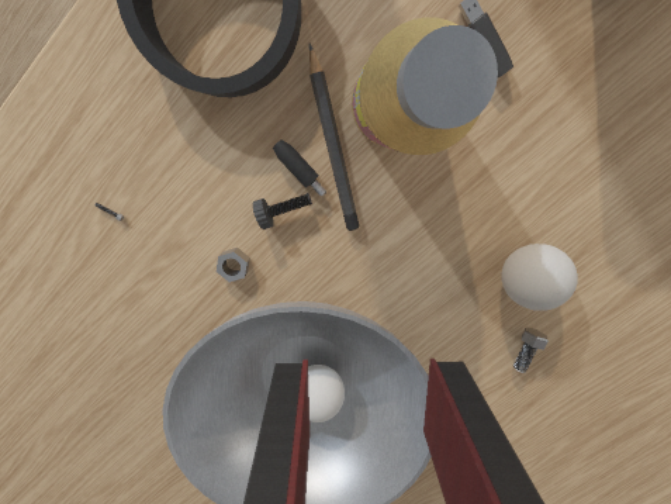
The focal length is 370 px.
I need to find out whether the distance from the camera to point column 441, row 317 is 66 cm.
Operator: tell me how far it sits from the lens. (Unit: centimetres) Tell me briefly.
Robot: Maybe 26.9 cm.
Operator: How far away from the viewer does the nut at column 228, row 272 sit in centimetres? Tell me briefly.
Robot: Looks like 25 cm.
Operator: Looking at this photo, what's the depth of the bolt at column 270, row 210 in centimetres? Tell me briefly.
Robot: Estimated at 23.1 cm.
